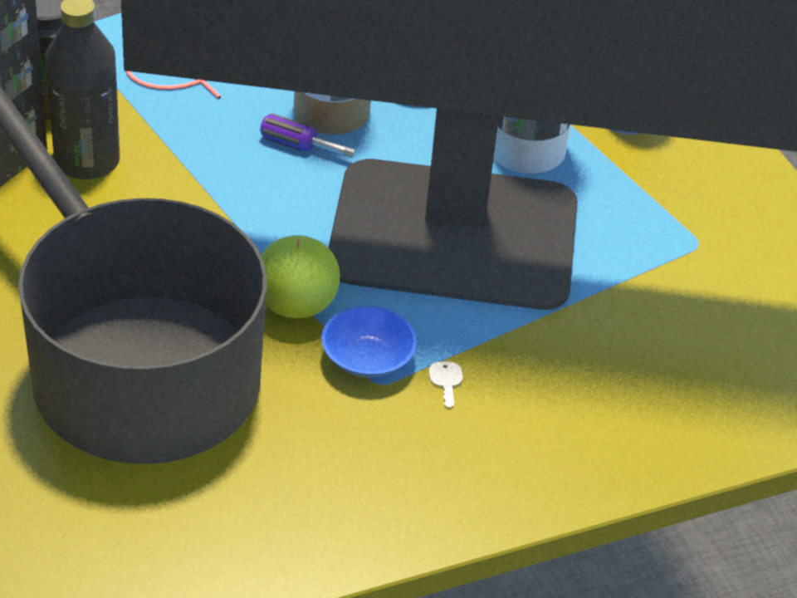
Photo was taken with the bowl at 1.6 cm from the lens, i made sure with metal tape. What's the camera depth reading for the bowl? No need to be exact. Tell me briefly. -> About 1.6 m, going by the photo. Is 1.6 cm a typo?
